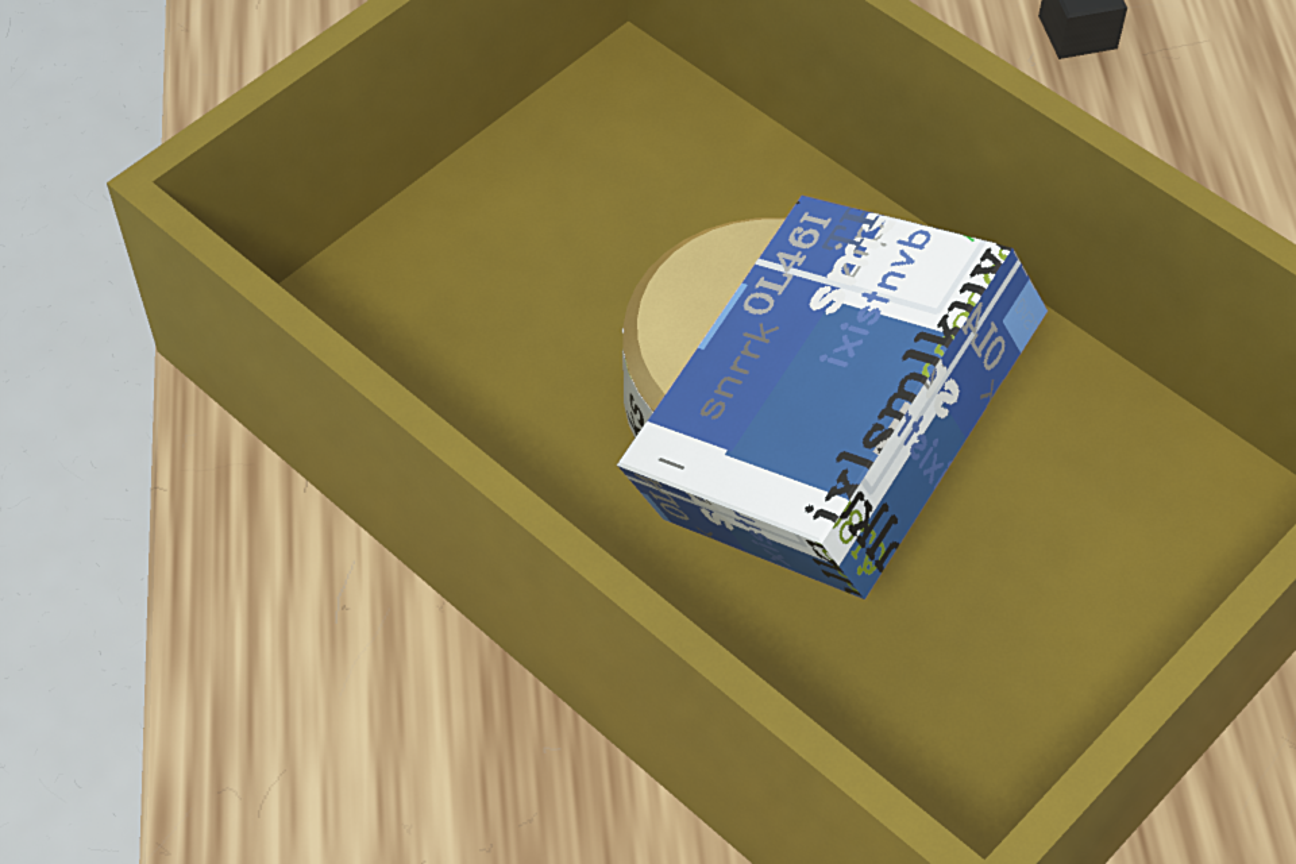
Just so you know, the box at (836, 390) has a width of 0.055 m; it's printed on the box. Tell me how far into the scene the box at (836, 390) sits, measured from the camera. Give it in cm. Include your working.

Physical size ≈ 5.5 cm (your figure)
Edge pixels: (723, 310), (953, 456)
Apparent size = √((953 - 723)² + (456 - 310)²) = 272 px
Focal length ≈ 2220 px
Distance from the camera = focal length · physical size / apparent size = 2220 · 5.5 / 272 = 44.9 cm
